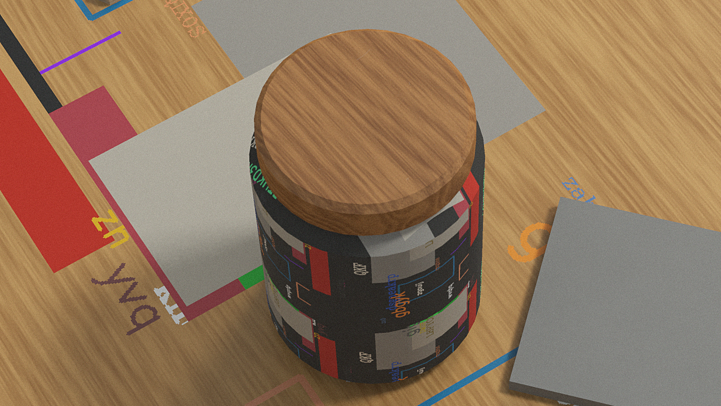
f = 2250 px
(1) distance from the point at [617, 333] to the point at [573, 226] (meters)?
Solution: Approximately 0.04 metres.
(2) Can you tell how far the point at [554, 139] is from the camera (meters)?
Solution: Approximately 0.726 metres.
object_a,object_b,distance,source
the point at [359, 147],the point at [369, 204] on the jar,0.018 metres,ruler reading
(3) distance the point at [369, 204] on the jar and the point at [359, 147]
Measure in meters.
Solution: 0.018 metres.
